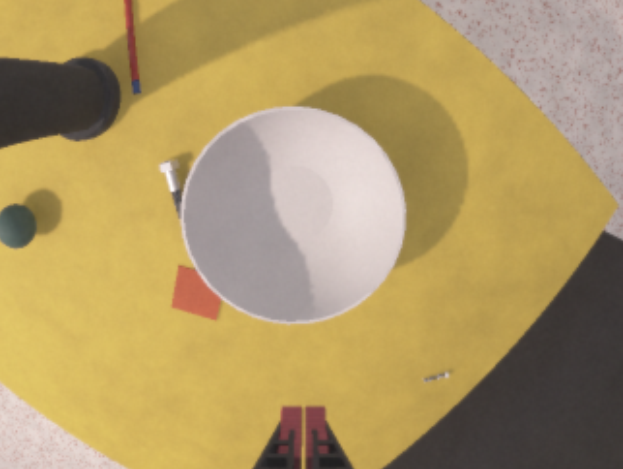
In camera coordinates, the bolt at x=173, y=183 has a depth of 378 mm.
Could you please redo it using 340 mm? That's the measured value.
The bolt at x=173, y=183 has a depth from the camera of 340 mm.
